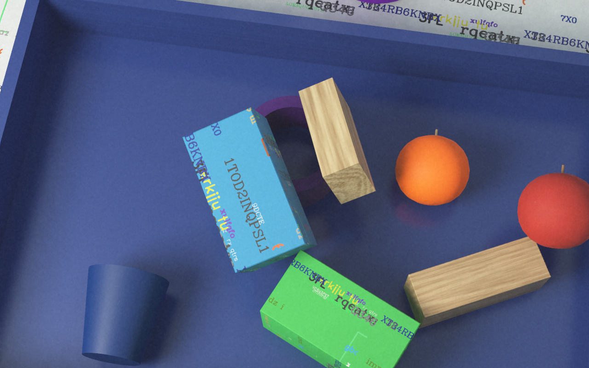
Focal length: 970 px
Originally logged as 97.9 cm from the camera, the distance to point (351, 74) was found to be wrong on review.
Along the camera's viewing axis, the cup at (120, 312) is 86.3 cm out.
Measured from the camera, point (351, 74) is 101.5 cm away.
